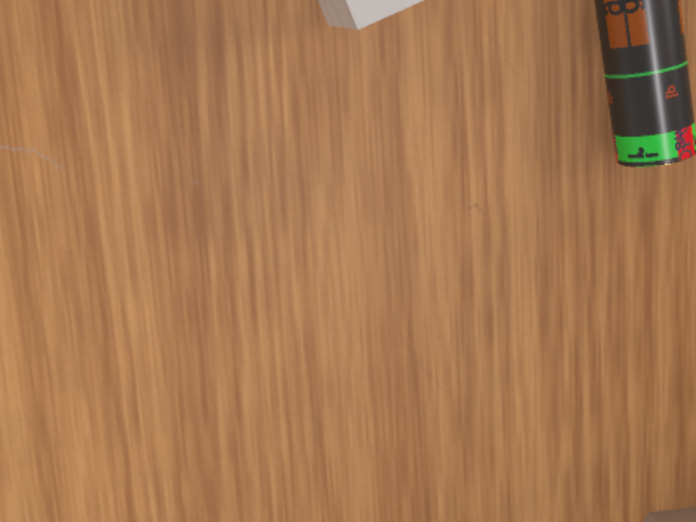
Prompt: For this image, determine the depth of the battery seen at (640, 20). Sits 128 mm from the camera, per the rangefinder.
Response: That's given as 128 mm.

